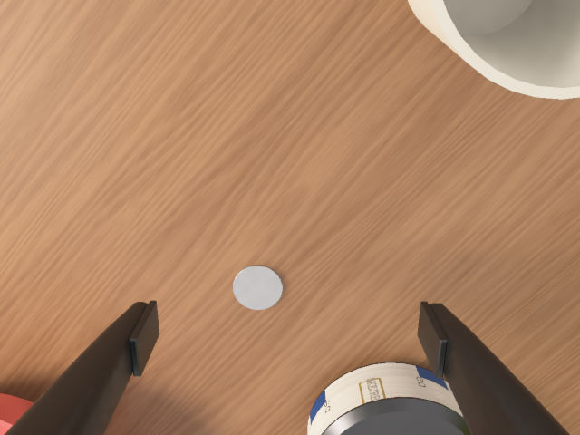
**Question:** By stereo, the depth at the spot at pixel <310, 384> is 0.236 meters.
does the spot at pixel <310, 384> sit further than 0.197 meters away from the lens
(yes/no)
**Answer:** Yes.

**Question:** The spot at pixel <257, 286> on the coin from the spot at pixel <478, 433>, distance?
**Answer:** 0.12 meters.

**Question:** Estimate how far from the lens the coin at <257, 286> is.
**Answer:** 0.215 meters.

